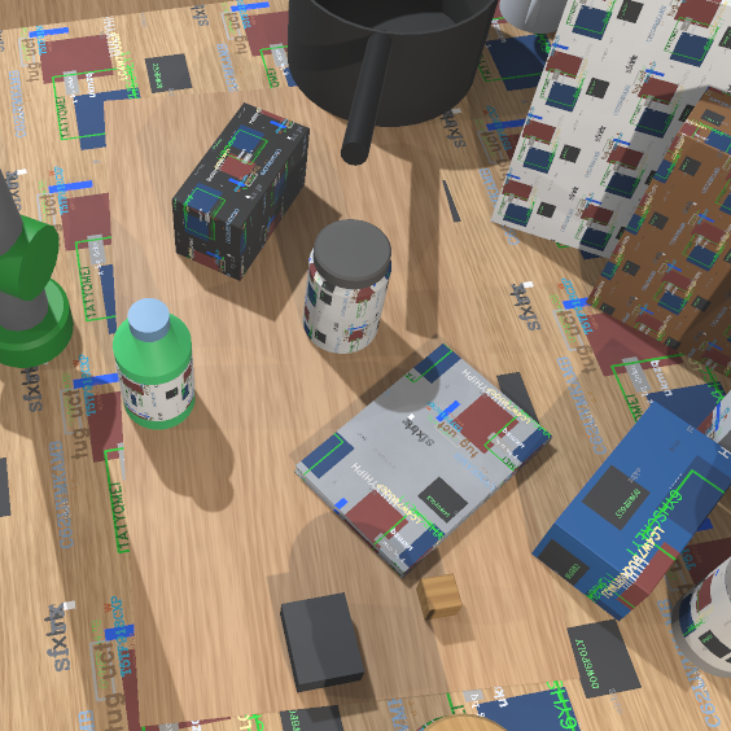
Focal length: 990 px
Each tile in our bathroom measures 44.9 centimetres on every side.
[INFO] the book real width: 11.8 centimetres
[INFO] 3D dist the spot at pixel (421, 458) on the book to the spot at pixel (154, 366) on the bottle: 22.5 centimetres
